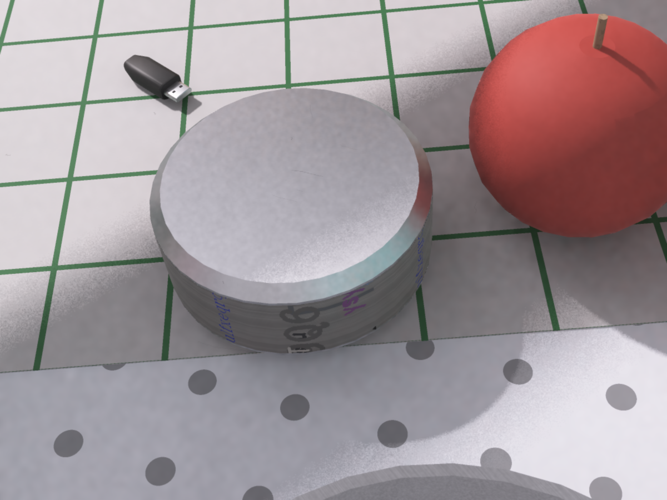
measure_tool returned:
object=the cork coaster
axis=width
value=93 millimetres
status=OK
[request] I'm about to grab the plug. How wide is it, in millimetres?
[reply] 11 millimetres
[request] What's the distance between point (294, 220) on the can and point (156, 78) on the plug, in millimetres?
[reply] 114 millimetres
